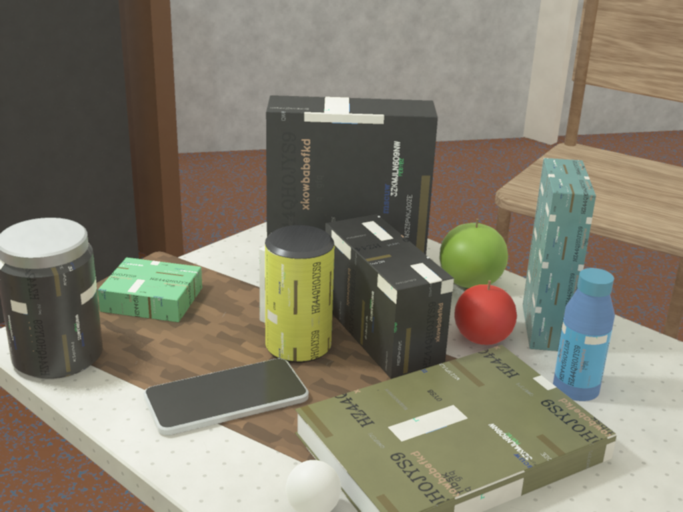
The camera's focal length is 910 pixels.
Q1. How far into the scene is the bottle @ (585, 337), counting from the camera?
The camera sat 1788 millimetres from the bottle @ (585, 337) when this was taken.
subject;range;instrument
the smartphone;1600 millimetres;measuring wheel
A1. 1788 millimetres

